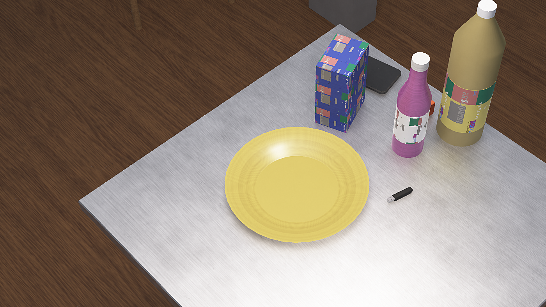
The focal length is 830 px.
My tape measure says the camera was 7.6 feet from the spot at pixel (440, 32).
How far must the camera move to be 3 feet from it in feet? 4.6 feet.
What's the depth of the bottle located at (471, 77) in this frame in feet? 3.5 feet.
